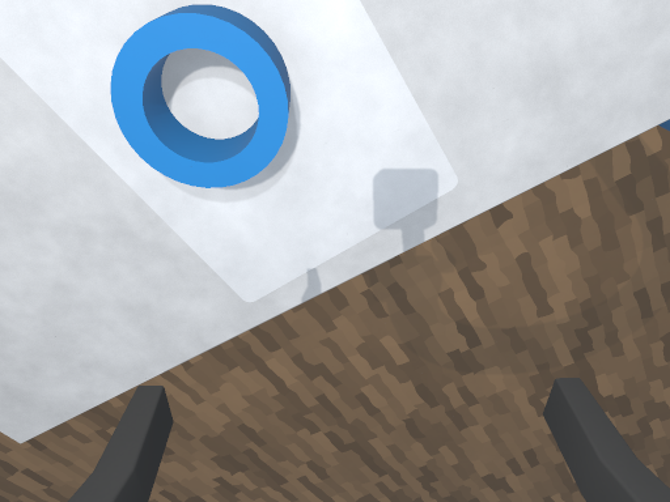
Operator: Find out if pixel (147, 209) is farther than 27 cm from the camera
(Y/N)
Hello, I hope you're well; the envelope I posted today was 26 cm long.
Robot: Y
